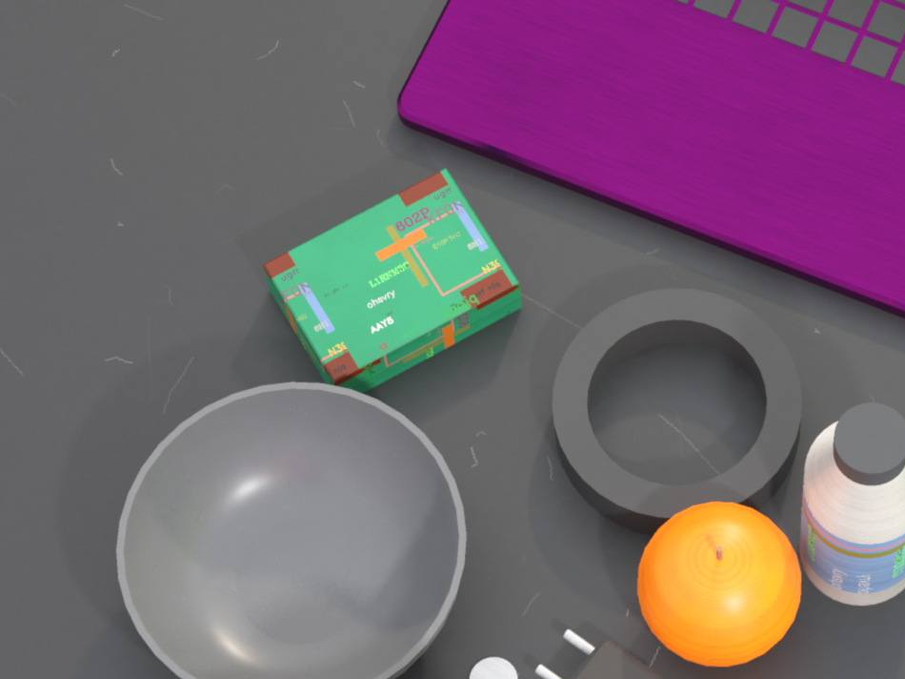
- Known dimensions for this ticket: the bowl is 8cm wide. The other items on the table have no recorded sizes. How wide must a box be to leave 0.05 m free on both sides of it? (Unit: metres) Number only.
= 0.18
